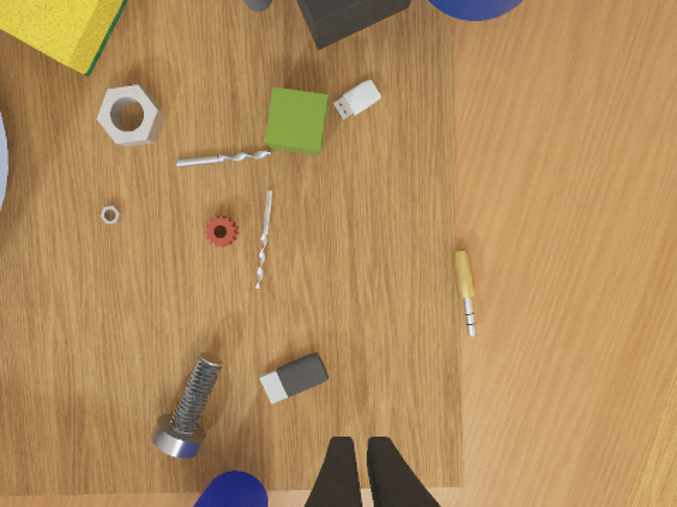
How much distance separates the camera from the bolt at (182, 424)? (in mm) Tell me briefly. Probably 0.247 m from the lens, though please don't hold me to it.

Roughly 412 mm from the viewpoint.

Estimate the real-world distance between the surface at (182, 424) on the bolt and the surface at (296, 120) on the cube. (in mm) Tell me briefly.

The distance is about 232 mm.

